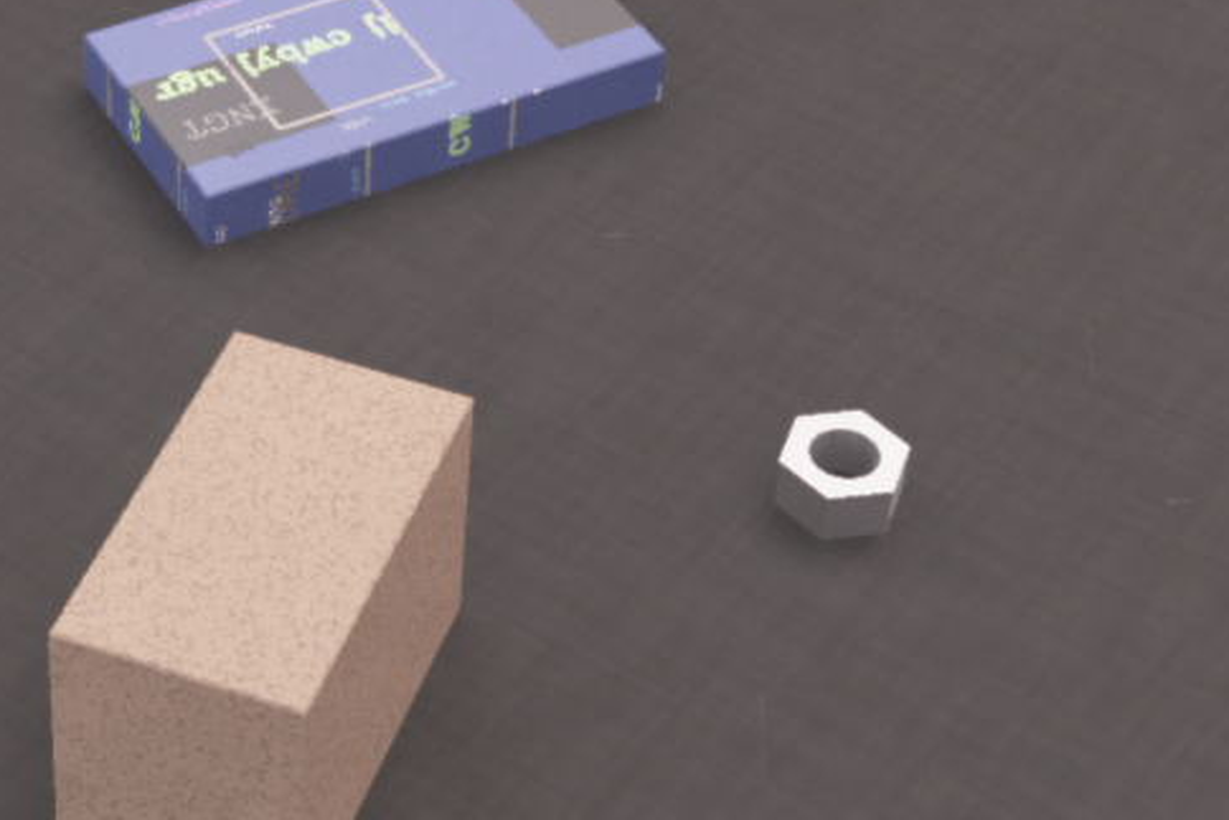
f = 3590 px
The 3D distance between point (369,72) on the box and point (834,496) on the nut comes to 220 millimetres.
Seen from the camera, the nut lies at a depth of 987 millimetres.
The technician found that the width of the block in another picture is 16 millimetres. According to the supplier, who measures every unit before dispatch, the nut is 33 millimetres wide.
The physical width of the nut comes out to 33 millimetres.
